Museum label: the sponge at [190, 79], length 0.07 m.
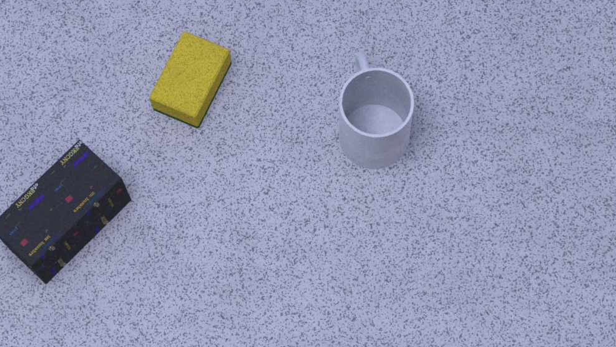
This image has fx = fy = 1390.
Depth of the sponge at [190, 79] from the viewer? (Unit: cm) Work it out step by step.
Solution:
Physical size = 7.0 cm, as given
Opposite edges: (171, 117), (209, 41)
Apparent size = √((209 − 171)² + (117 − 41)²) = 85 px
Distance = focal length × physical size ÷ apparent size = 1390 × 7.0 ÷ 85 = 114.5 cm
